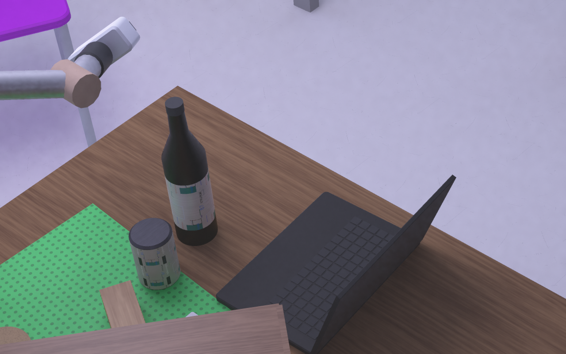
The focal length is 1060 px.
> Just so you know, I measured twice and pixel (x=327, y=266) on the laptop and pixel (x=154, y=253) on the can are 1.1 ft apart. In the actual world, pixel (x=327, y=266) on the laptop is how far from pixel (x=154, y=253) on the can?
1.1 ft
